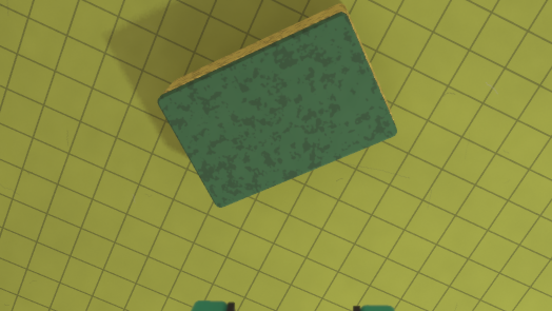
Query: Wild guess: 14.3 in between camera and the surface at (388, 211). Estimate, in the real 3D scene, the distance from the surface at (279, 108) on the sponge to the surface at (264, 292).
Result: 4.9 in.
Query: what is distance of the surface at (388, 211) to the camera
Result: 12.7 in.
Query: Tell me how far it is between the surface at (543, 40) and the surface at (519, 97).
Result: 1.1 in.
